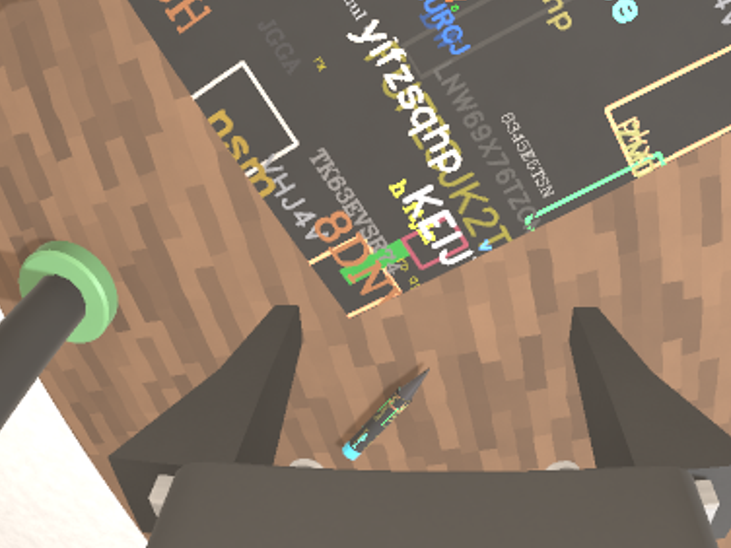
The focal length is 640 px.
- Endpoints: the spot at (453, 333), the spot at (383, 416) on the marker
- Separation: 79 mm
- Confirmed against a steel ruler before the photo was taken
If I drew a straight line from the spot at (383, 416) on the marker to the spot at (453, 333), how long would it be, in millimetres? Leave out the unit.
79
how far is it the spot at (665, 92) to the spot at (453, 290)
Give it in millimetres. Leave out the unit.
173
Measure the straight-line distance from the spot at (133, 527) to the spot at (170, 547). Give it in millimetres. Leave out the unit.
1968
